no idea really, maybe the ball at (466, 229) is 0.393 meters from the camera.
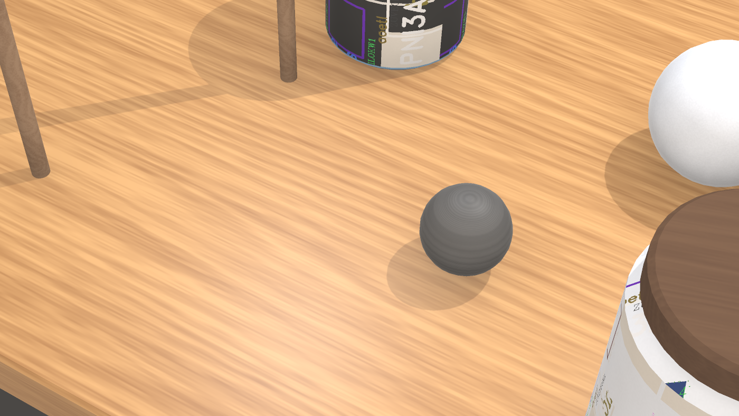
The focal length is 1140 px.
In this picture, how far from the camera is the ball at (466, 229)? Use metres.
That's 0.47 meters.
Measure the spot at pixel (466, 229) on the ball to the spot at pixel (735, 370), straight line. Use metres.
roughly 0.167 meters
